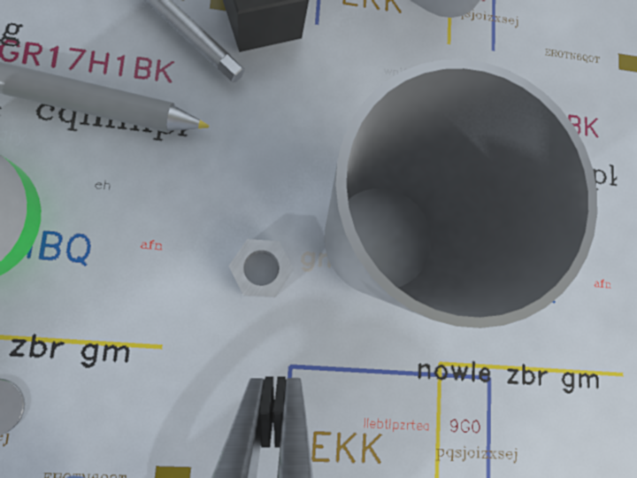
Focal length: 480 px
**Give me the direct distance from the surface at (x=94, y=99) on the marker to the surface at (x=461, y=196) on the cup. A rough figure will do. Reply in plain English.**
A string stretched from the surface at (x=94, y=99) on the marker to the surface at (x=461, y=196) on the cup would measure 17 cm.

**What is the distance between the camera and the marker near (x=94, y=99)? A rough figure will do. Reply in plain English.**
Measured from the camera, the marker near (x=94, y=99) is 22 cm away.

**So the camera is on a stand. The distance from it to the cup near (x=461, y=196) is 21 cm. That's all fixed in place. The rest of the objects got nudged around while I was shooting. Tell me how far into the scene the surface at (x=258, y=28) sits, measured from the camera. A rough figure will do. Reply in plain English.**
The surface at (x=258, y=28) sits 23 cm from the camera.

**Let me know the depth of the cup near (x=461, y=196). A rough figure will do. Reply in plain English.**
The cup near (x=461, y=196) is at a depth of 21 cm.

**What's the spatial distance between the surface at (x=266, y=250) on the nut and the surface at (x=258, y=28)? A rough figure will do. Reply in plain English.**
Straight-line distance, the surface at (x=266, y=250) on the nut to the surface at (x=258, y=28): 11 cm.

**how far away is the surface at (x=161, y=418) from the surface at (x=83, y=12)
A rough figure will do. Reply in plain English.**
The straight-line distance between the surface at (x=83, y=12) and the surface at (x=161, y=418) is 20 cm.

